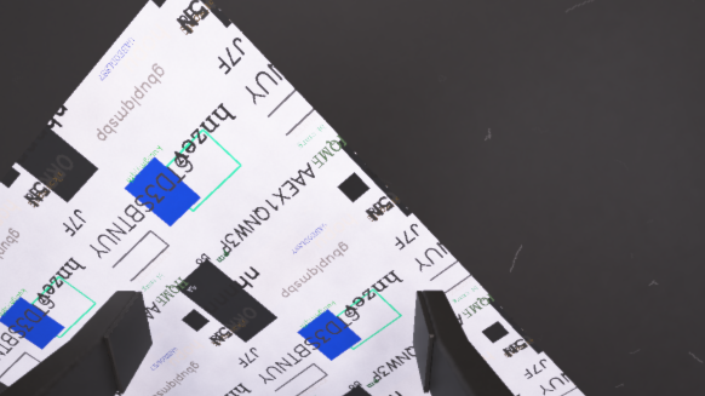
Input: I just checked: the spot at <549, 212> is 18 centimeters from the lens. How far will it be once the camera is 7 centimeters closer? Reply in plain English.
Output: That comes to 11 centimeters.
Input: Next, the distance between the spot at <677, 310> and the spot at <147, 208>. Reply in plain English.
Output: I get 24 centimeters.
